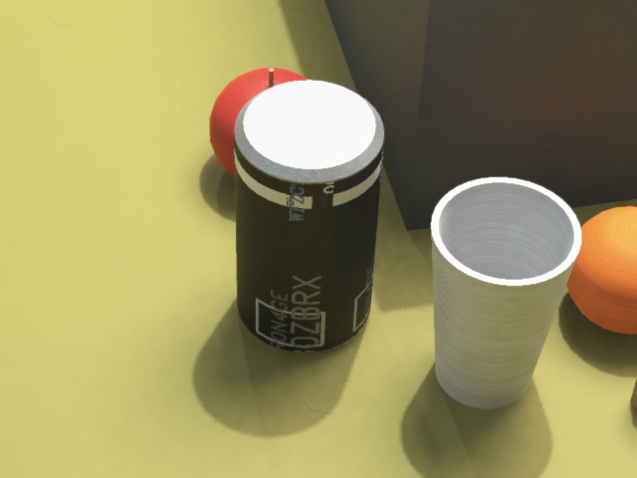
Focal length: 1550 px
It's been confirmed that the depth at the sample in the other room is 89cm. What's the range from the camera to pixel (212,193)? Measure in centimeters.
81.8
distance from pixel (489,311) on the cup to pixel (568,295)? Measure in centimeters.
12.3
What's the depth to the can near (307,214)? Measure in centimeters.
67.1
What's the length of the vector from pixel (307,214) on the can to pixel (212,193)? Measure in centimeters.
15.7
